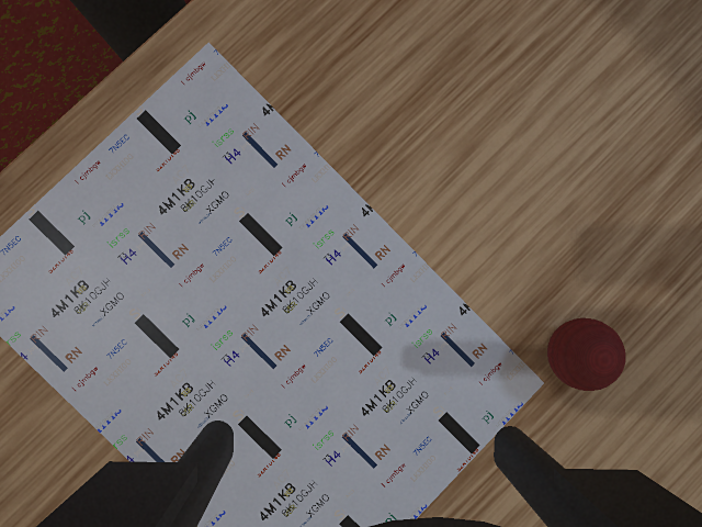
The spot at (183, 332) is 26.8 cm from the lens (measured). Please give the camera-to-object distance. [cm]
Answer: 26.8 cm.
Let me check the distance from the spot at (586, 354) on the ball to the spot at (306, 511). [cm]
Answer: I get 15.7 cm.
